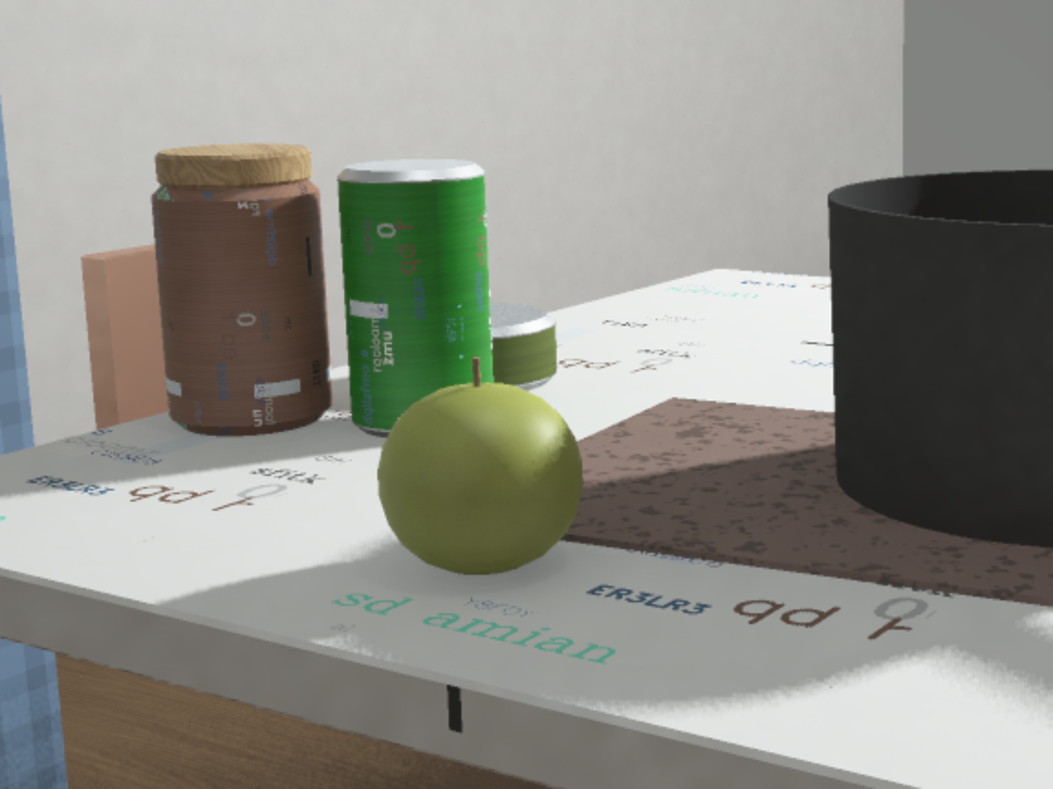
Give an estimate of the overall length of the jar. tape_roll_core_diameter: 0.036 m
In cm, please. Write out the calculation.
Depth ≈ 78.0 cm
Endpoints: (232, 145), (251, 434)
Size in pixels = √((251 − 232)² + (434 − 145)²) = 290 px
Focal length ≈ 1730 px
Real size = depth × size in pixels ÷ focal length = 78.0 × 290 ÷ 1730 = 13.1 cm
